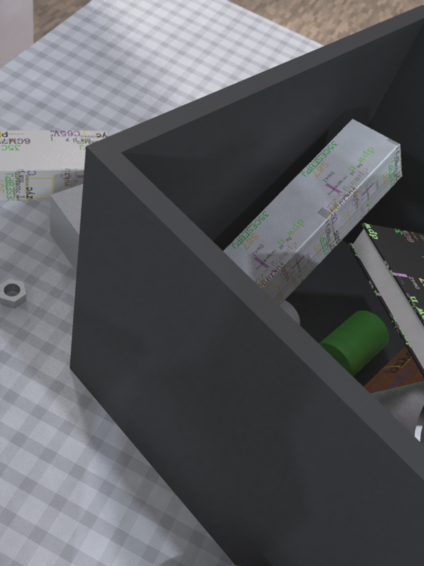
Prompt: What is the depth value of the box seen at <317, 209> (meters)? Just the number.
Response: 0.407

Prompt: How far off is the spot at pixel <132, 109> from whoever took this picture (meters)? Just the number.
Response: 0.642

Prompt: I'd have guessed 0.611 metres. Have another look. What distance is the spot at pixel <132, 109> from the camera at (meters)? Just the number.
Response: 0.642

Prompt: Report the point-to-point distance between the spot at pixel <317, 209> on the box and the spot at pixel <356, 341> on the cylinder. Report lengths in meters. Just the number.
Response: 0.126

